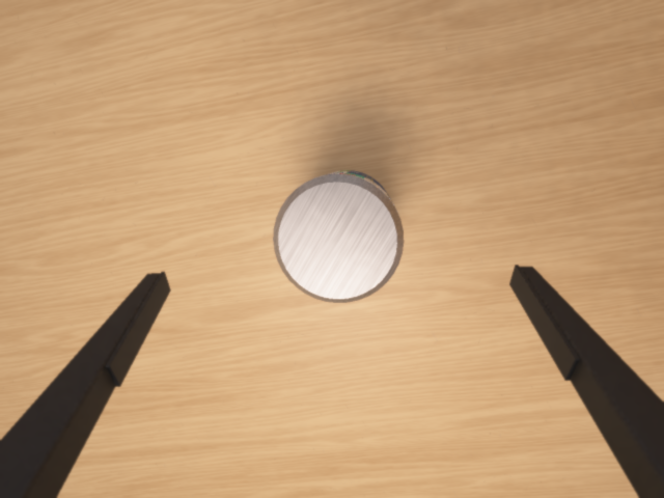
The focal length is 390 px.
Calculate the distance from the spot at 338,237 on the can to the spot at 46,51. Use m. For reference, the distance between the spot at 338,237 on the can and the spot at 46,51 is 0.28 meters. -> 0.28 meters
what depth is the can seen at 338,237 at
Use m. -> Around 0.204 meters
